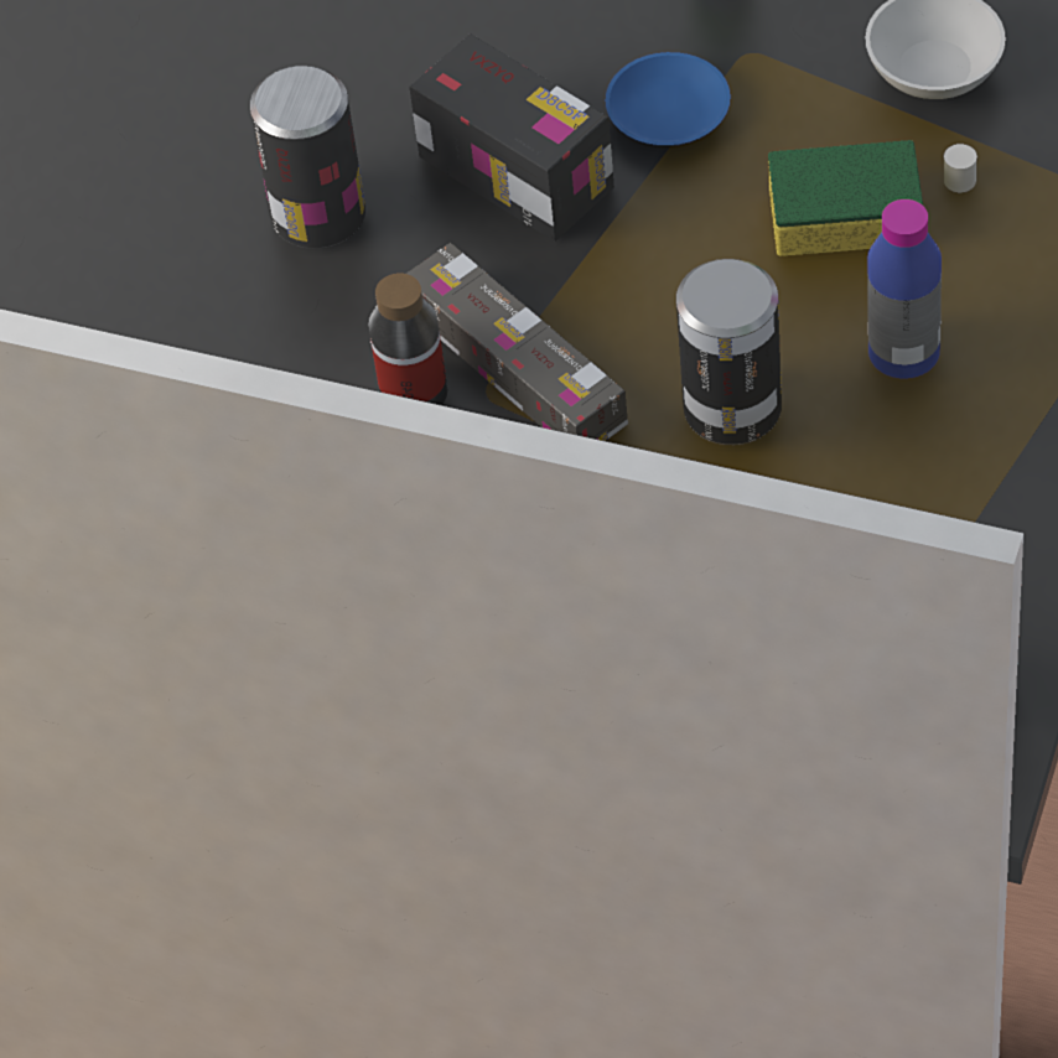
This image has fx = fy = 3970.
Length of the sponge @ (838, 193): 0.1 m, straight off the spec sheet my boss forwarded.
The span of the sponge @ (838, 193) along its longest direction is 0.1 m.
